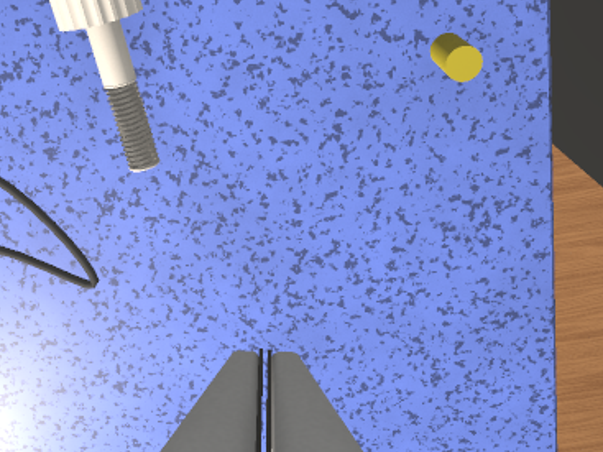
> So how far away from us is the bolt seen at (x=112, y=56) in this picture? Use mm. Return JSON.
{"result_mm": 302}
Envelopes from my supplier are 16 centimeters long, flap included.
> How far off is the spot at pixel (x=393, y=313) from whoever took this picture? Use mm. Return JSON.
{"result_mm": 401}
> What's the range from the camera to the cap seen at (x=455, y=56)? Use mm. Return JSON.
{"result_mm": 309}
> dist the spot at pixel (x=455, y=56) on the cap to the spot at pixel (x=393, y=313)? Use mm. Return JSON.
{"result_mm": 154}
